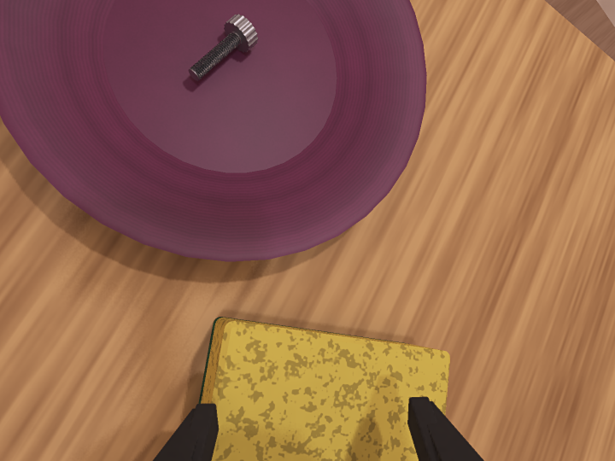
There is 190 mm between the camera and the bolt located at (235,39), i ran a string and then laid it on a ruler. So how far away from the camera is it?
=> 190 mm
